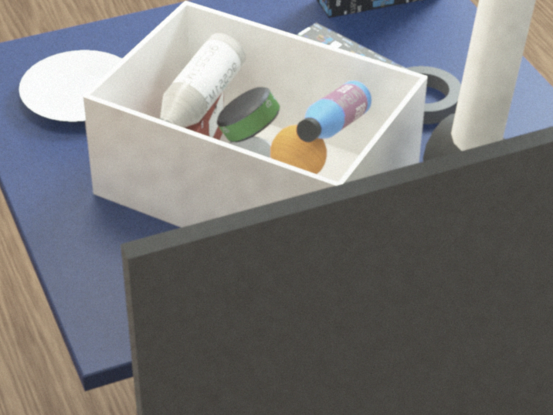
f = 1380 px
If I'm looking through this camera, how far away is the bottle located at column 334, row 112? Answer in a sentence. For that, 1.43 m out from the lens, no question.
The z-distance from the camera to the bottle located at column 334, row 112 is 1.43 m.
